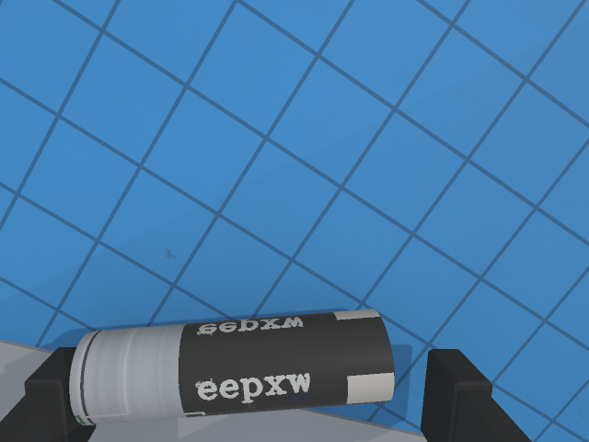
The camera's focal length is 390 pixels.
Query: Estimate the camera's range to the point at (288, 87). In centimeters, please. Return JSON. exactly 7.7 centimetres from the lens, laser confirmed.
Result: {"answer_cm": 7.7}
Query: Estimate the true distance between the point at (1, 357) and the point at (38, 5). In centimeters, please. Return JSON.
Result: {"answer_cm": 7.4}
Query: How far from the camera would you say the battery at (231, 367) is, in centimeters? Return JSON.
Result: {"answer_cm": 6.9}
